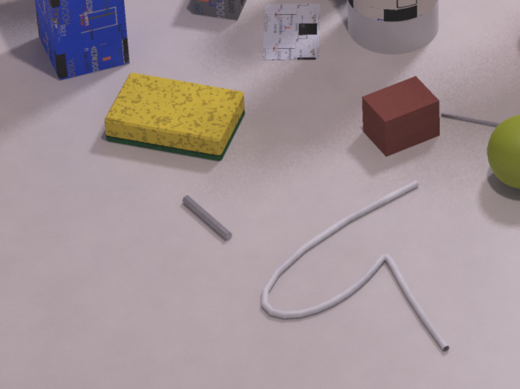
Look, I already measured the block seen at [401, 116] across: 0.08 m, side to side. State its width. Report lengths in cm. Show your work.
True size = 8.0 cm (given)
No estimate is needed, so the answer is 8.0 cm.
